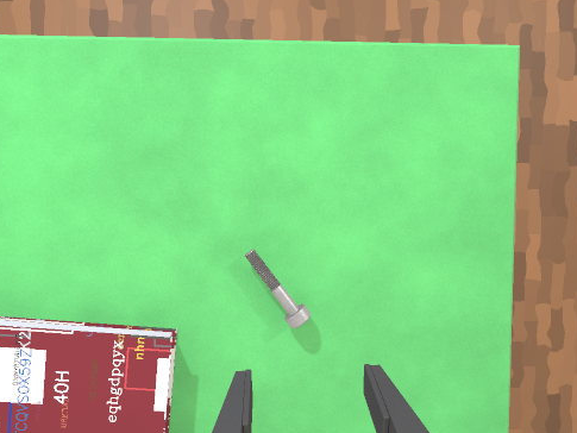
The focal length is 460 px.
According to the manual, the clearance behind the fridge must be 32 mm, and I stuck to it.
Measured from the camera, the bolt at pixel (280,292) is 212 mm away.
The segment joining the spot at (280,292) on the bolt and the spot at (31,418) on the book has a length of 122 mm.
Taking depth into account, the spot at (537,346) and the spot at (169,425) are 1035 mm apart.
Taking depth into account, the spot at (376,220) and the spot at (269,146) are 62 mm apart.
